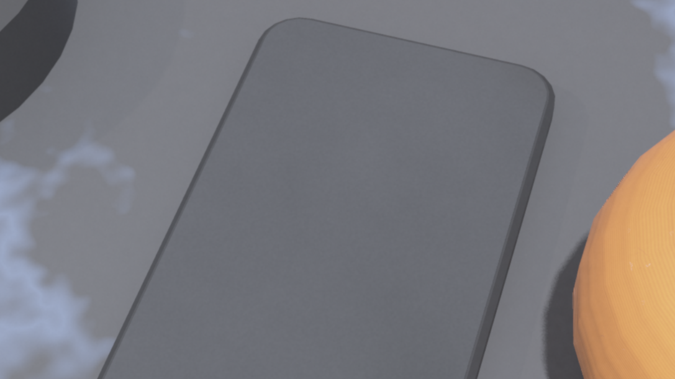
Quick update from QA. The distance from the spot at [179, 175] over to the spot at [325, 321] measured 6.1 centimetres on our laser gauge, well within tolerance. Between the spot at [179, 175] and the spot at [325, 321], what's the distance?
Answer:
The answer is 6.1 centimetres.
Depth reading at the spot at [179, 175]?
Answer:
It's 31.5 centimetres away.
